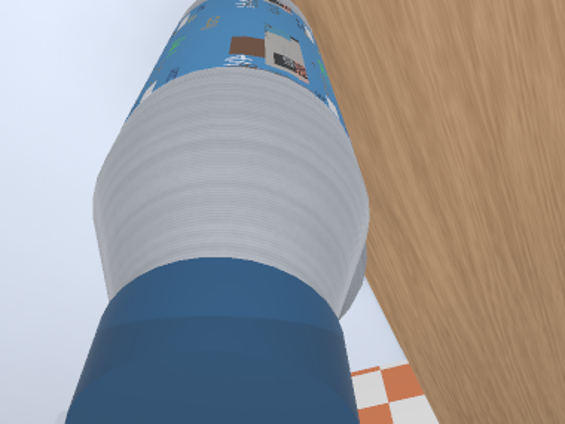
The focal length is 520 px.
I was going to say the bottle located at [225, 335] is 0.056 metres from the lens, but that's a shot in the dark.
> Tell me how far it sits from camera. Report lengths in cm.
roughly 4.5 cm
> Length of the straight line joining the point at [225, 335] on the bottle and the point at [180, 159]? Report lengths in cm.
roughly 2.9 cm
